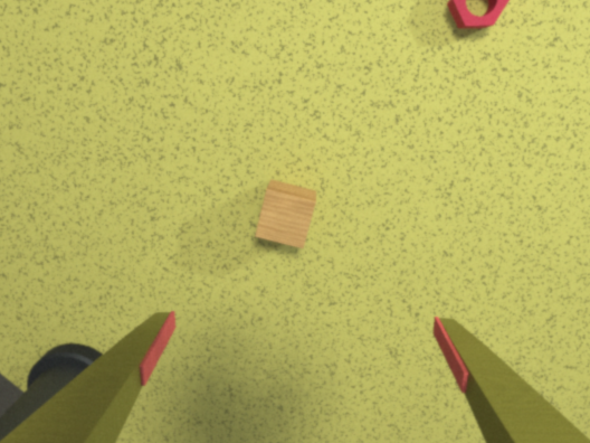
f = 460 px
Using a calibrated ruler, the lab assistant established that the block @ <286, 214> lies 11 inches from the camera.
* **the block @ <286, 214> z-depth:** 11 inches
